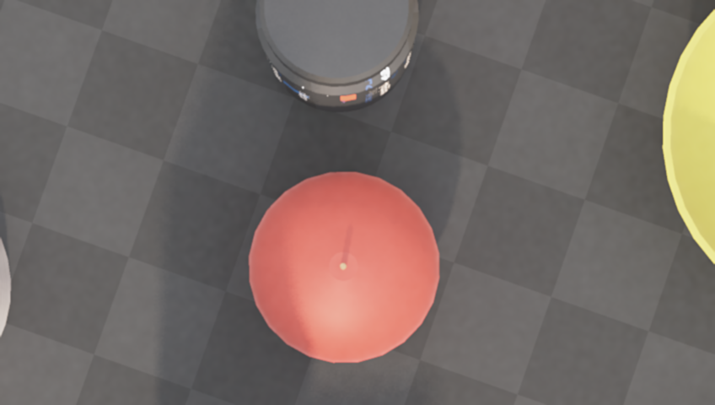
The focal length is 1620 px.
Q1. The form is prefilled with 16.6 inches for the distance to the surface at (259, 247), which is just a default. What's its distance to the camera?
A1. About 26.8 inches

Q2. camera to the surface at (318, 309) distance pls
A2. About 26.1 inches

